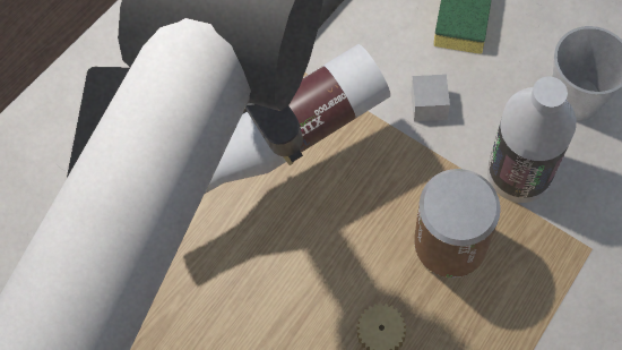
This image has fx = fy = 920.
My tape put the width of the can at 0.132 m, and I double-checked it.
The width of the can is 0.132 m.
